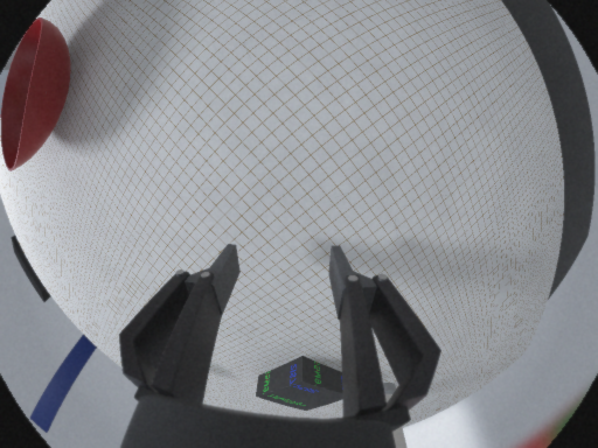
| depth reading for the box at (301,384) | 19 centimetres |
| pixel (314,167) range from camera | 13.8 centimetres |
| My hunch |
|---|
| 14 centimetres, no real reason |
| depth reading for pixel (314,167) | 13.8 centimetres |
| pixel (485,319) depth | 21.5 centimetres |
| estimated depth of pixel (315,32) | 9.9 centimetres |
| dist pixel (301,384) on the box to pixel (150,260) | 21.4 centimetres |
